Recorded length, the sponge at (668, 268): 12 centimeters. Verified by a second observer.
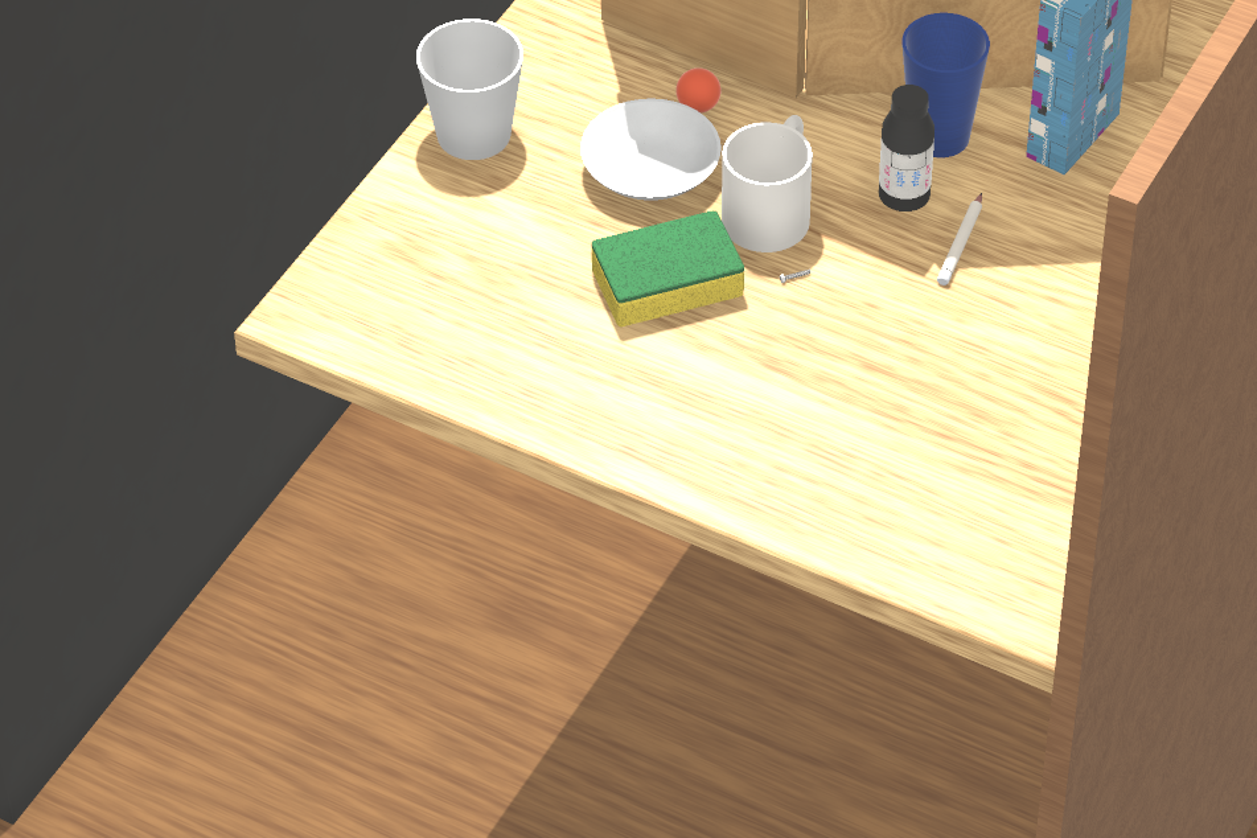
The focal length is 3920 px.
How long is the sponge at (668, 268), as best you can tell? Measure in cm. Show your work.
True size = 12.0 cm (given)
Answer: 12.0 cm
